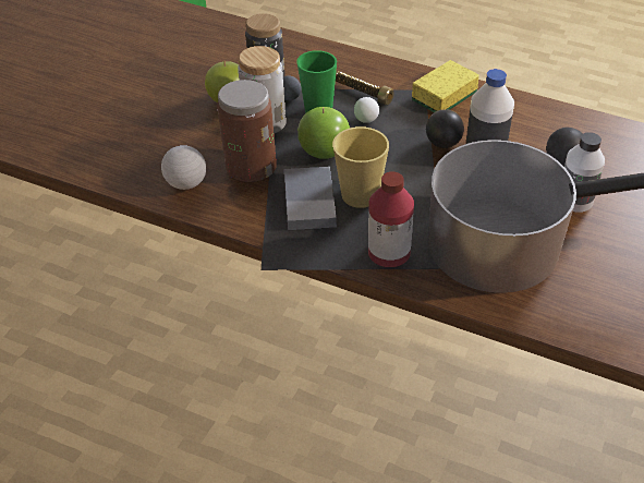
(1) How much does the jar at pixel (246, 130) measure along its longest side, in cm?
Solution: around 16 cm
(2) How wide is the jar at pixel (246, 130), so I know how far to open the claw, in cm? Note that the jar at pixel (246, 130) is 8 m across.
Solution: About 8 cm, going by the photo. Is 8 m a typo?
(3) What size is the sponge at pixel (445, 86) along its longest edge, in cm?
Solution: Estimated 11 cm.
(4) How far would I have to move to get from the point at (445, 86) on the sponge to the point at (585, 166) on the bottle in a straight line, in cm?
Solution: 33 cm or so.
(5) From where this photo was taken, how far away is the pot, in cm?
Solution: 129 cm from the camera.
